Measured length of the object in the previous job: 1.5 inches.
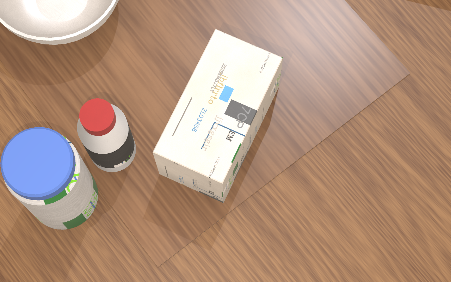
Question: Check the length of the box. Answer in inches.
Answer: Maybe 5.8 inches.

